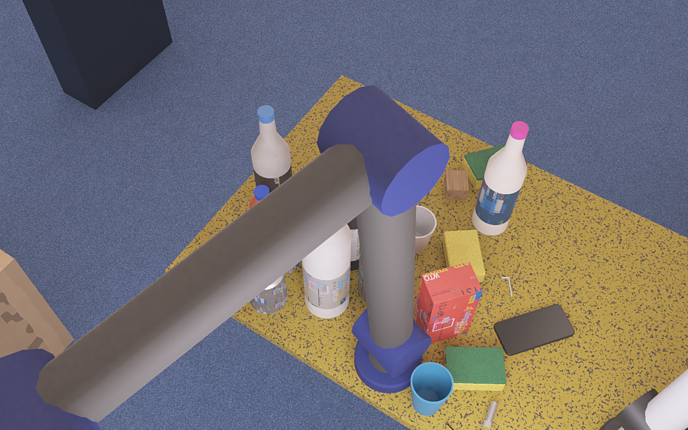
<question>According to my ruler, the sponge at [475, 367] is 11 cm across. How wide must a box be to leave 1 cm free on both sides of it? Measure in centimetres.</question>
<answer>13</answer>
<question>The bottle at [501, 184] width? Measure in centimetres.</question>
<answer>8</answer>
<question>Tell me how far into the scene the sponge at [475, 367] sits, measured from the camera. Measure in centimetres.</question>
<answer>133</answer>
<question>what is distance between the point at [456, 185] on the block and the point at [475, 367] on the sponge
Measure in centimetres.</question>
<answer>43</answer>
